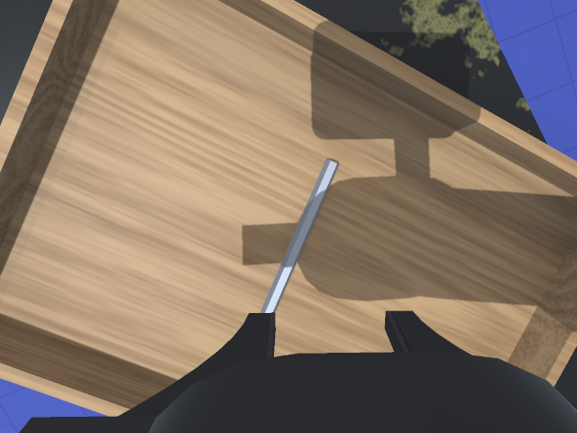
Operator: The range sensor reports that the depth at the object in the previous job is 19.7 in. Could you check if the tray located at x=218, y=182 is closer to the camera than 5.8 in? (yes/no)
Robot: No
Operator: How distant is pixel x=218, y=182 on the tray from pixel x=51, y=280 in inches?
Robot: 3.4
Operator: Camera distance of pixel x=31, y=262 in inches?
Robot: 6.9
